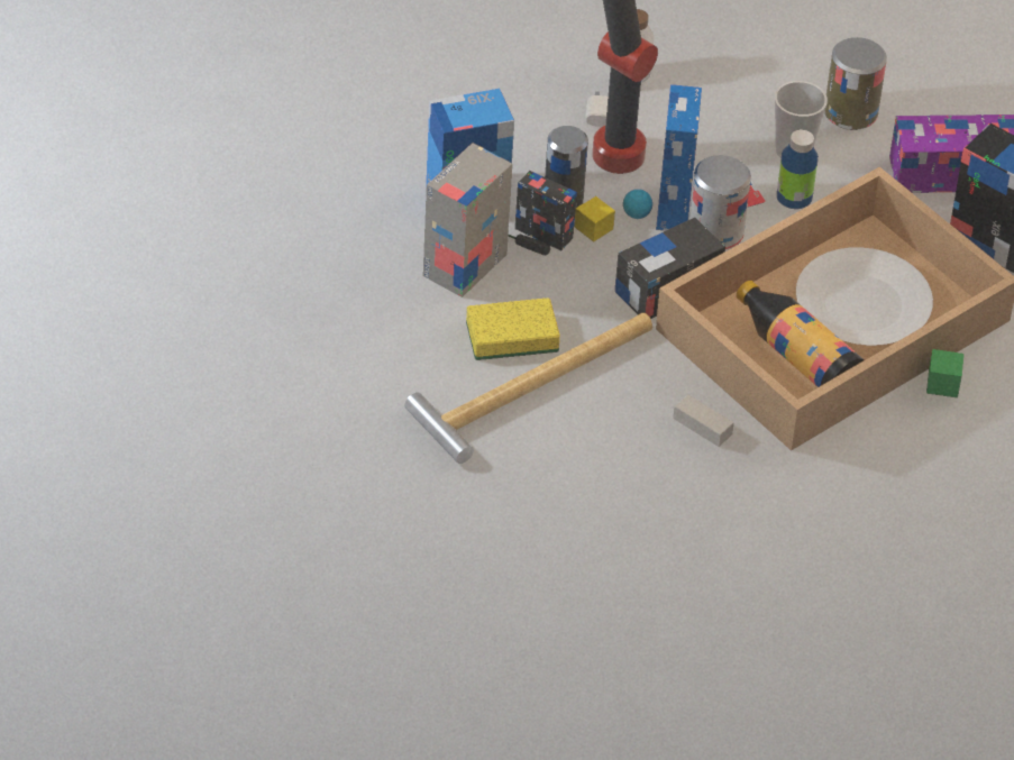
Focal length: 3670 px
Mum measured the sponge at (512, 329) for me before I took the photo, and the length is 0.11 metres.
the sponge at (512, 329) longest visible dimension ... 0.11 metres
